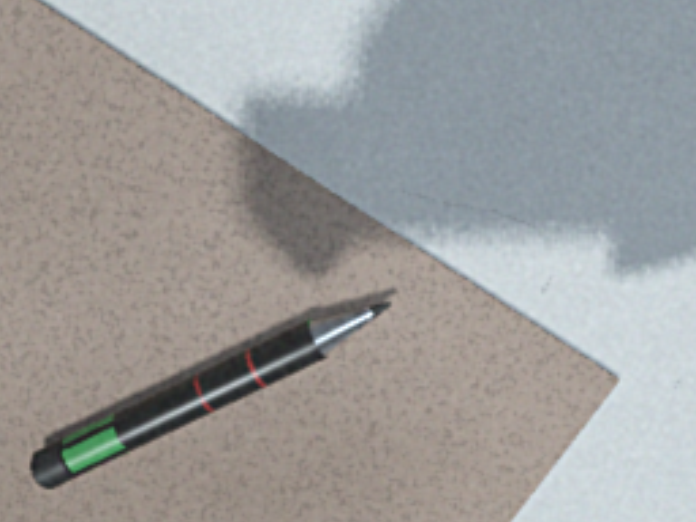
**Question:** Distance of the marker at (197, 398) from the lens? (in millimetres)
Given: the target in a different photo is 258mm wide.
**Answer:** Depth: 223mm.

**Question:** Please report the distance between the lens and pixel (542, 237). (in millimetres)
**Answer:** It's about 223mm away.

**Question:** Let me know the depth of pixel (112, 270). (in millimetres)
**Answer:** Approximately 227mm.

